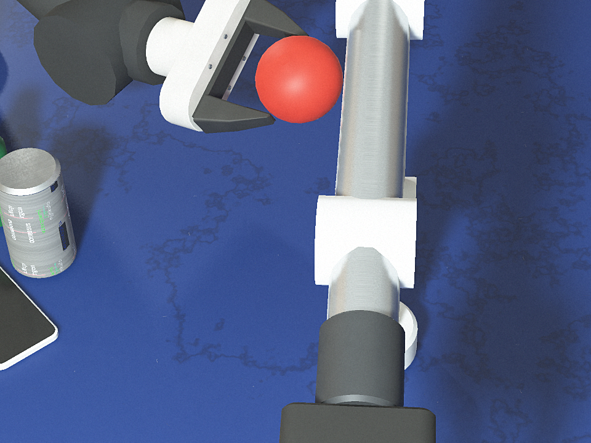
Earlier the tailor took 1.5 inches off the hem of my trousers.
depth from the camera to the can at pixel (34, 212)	53.1 inches
